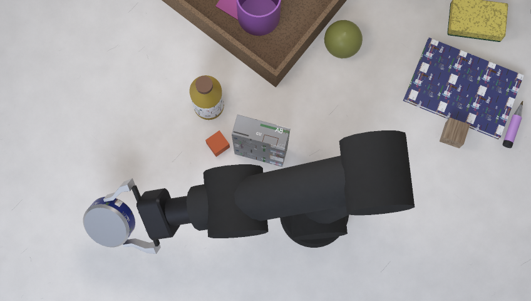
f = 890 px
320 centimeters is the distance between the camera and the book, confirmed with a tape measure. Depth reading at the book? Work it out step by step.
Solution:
Depth ≈ 320.0 cm (given)
Answer: 320.0 cm
